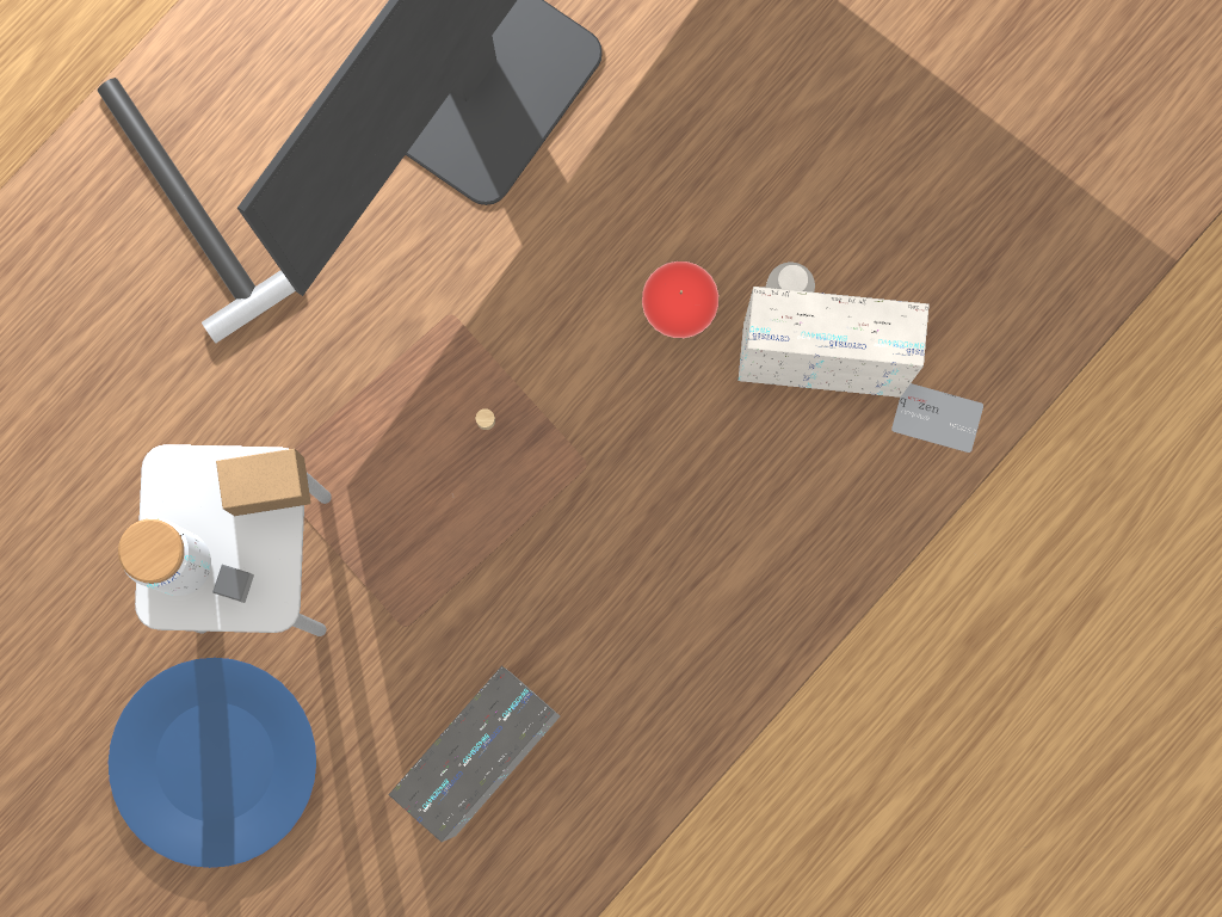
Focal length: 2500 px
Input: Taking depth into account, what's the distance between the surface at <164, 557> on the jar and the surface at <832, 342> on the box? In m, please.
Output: They're about 0.68 m apart.
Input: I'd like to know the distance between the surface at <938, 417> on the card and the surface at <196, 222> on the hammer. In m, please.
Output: About 0.8 m.
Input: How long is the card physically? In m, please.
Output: My estimate is 0.09 m.
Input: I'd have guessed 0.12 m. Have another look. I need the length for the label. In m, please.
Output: It's about 0.09 m long.
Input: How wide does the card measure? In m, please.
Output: My estimate is 0.05 m.
